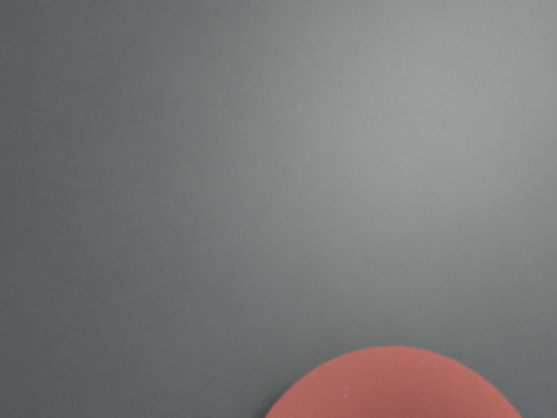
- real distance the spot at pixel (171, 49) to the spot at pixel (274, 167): 9 cm.
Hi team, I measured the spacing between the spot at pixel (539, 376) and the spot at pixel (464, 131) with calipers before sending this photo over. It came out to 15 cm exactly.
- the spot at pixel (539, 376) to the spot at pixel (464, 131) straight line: 15 cm.
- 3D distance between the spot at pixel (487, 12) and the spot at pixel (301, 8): 13 cm.
